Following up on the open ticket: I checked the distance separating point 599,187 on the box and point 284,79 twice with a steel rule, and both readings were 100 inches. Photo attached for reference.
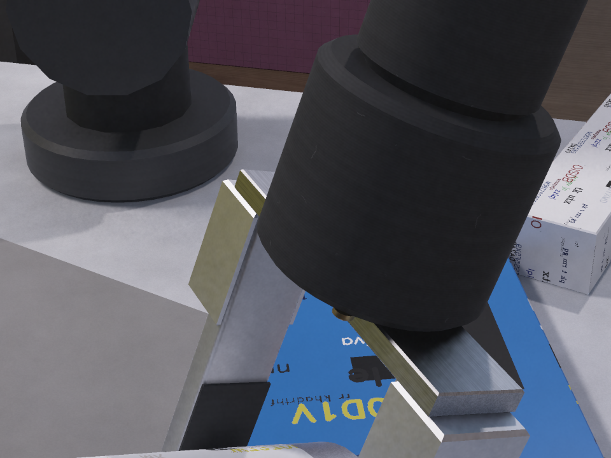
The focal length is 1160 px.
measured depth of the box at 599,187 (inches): 28.7
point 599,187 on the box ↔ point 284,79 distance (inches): 100
